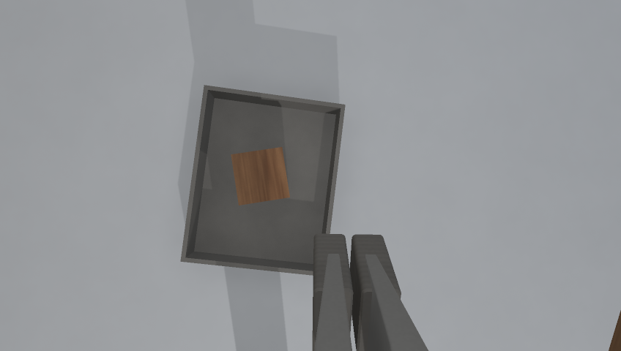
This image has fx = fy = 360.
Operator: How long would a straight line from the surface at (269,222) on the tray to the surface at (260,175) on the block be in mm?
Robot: 71mm.
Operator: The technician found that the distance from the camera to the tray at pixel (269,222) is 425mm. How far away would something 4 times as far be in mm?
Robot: 1700mm.
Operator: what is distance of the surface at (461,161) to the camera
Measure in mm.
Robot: 448mm.
